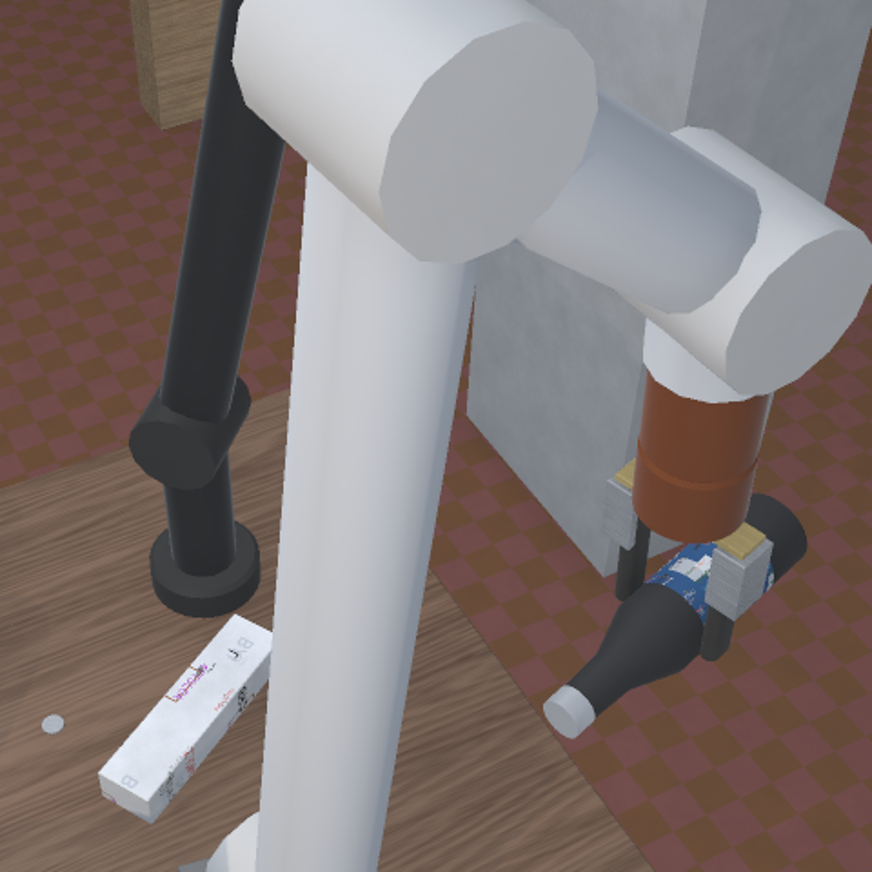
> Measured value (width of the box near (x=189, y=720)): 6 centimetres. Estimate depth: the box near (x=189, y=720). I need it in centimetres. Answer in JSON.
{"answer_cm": 130.2}
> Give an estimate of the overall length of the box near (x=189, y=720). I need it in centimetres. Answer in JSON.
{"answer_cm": 20.4}
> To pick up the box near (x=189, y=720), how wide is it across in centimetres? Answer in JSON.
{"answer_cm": 6}
